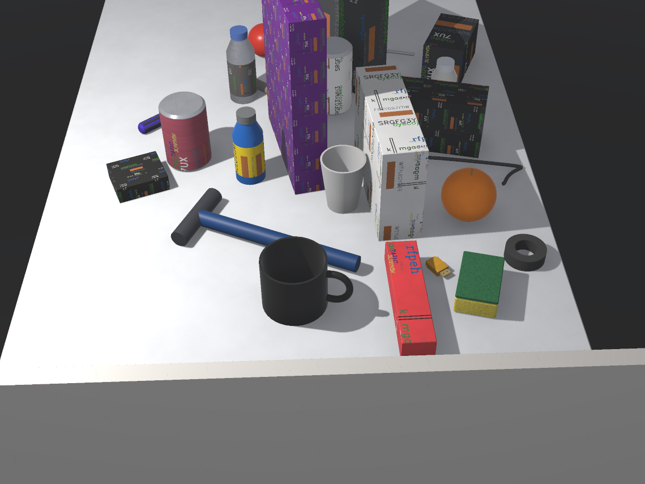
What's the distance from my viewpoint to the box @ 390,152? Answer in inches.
47.5

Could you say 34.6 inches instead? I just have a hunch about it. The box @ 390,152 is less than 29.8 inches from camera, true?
No

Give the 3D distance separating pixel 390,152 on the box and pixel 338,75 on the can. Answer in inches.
13

